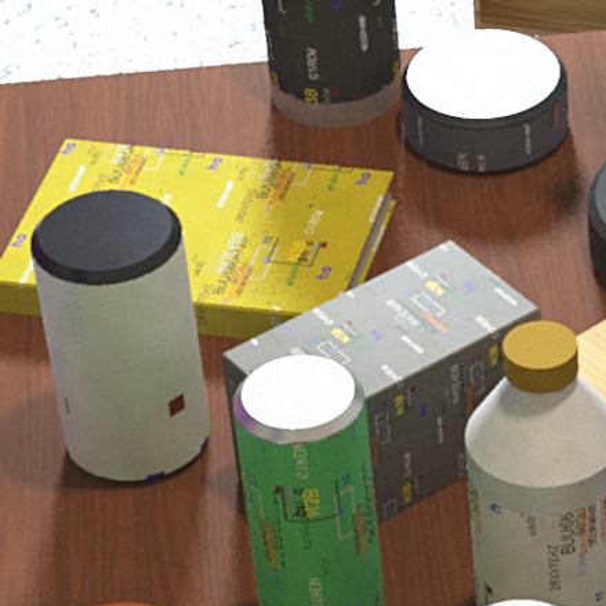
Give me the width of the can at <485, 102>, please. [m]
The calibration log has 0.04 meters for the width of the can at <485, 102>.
0.04 meters.

